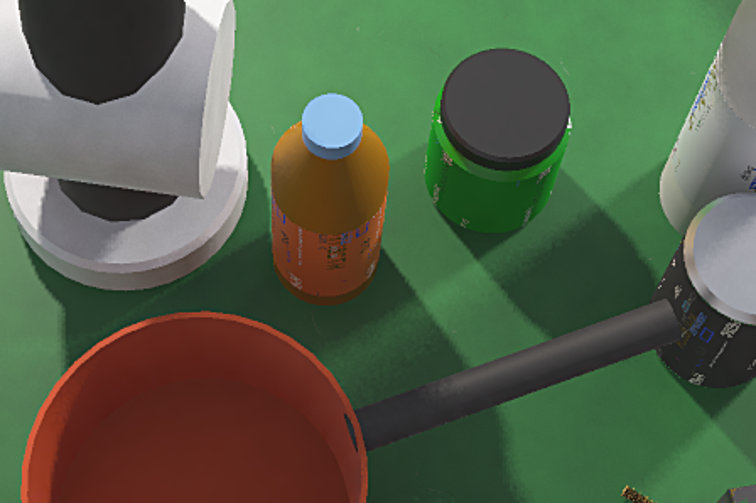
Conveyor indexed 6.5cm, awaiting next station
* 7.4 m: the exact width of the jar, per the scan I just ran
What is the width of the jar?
7.4 m can't be right. It looks like about 7.4cm.
